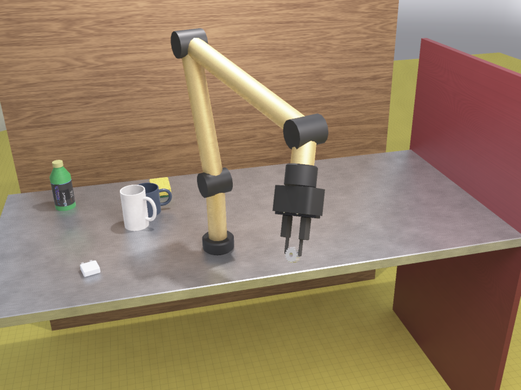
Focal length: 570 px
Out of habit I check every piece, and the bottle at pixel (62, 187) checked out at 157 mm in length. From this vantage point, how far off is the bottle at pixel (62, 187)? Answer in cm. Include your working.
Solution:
True size ≈ 15.7 cm (your figure)
Endpoints: (56, 160), (66, 210)
Size in pixels = sqrt((66 - 56)^2 + (210 - 160)^2) = 51 px
Depth = focal length * true size / size in pixels = 570 * 15.7 / 51 = 175.5 cm
